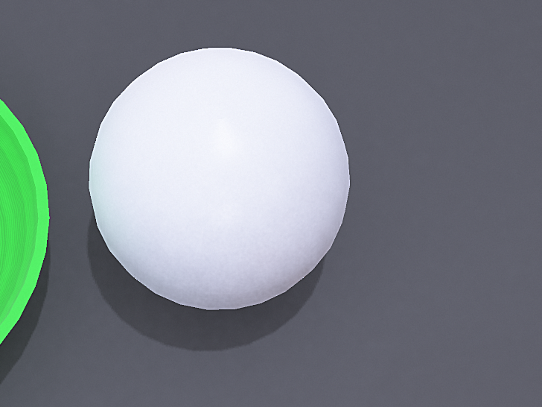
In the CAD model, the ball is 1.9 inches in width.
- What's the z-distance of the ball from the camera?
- 7.6 inches.
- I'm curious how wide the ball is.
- 1.9 inches.
